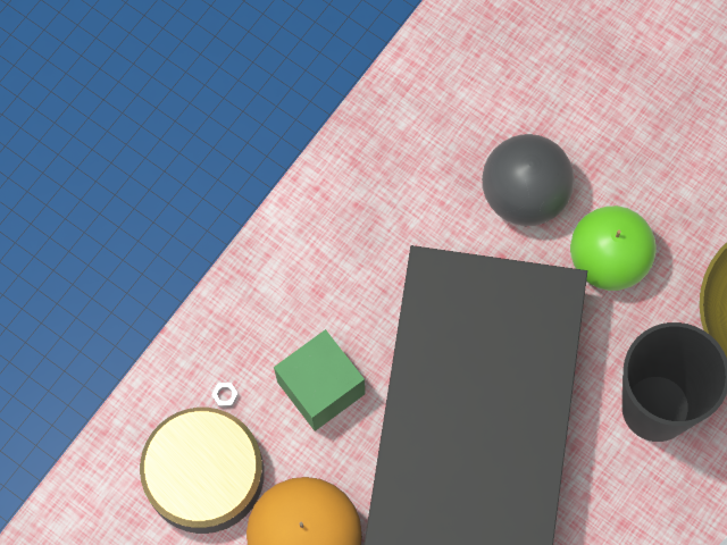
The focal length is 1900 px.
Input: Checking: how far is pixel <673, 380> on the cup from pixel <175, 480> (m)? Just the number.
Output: 0.36
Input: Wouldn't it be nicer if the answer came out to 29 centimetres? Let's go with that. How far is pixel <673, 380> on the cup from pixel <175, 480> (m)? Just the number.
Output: 0.36
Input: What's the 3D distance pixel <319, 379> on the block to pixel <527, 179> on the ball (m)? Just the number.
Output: 0.2
